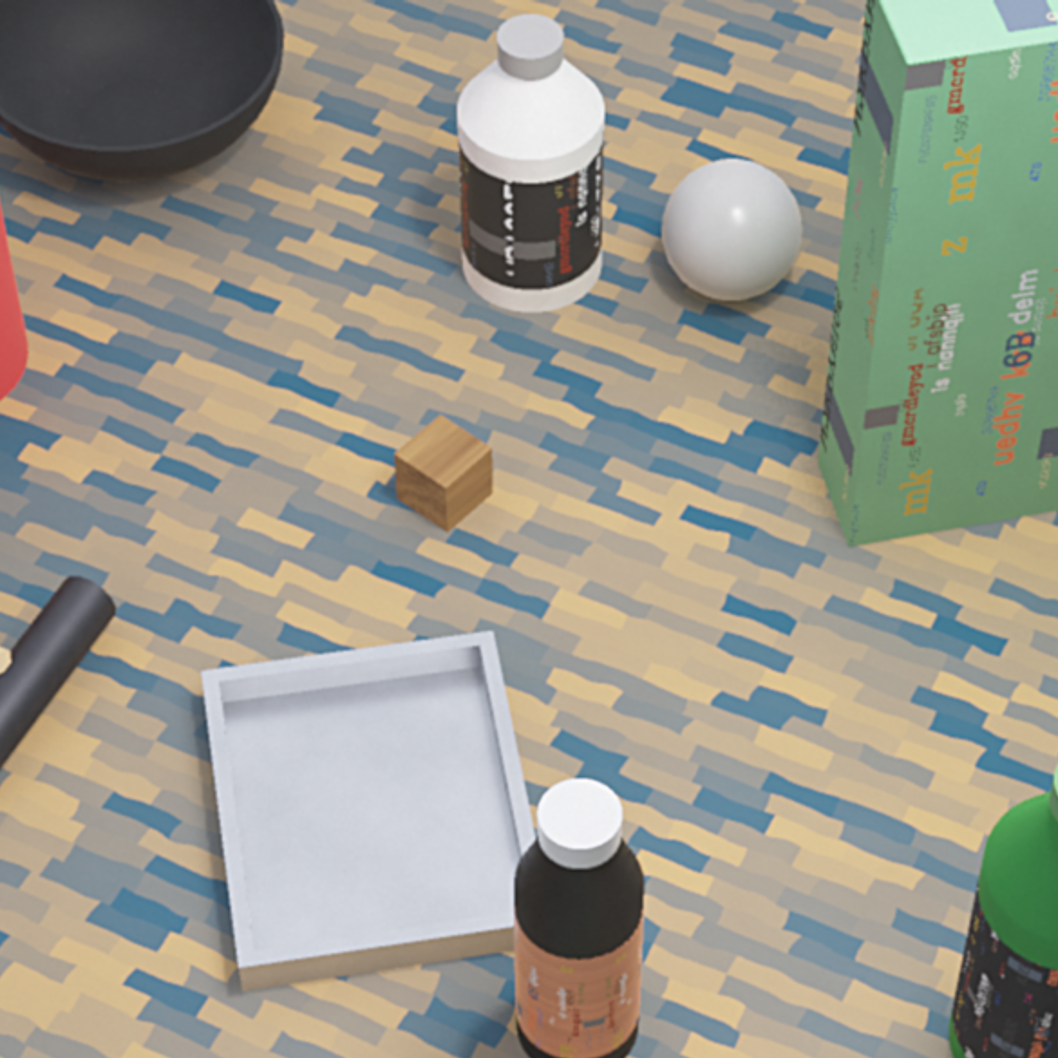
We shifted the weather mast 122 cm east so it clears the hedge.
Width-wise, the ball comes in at 6.5 cm.
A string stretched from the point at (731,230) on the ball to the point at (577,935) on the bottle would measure 42.3 cm.
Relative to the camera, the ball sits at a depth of 138.5 cm.
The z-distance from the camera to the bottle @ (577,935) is 108.8 cm.
